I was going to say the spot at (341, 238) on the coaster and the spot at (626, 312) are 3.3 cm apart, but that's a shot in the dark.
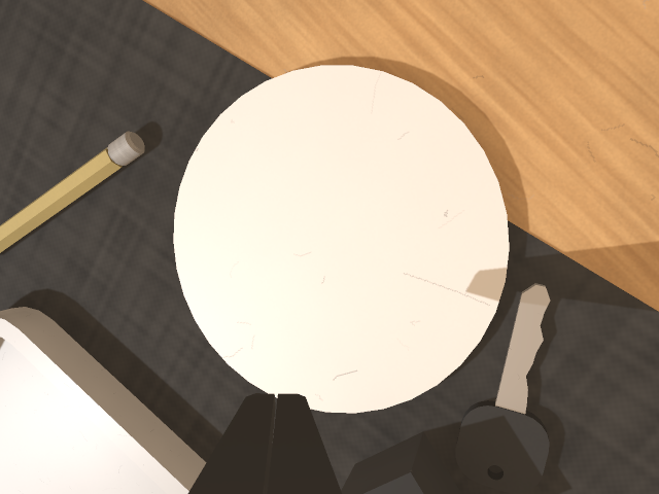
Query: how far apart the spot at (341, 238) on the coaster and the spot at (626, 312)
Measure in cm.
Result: Around 7.2 cm
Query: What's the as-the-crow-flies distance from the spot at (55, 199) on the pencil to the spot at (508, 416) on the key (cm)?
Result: Around 14.9 cm
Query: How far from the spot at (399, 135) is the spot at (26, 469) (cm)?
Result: Around 17.5 cm
